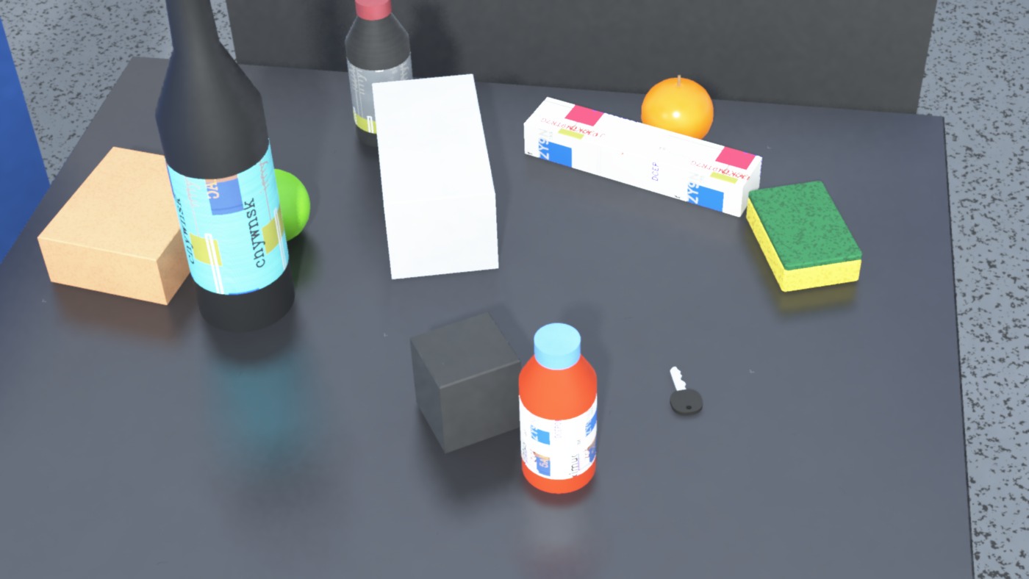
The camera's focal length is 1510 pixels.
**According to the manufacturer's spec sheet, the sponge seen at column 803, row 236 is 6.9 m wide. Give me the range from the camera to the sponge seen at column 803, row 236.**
~119.6 cm

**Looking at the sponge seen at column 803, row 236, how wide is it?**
About 6.9 cm, going by the photo. Is 6.9 m a typo?

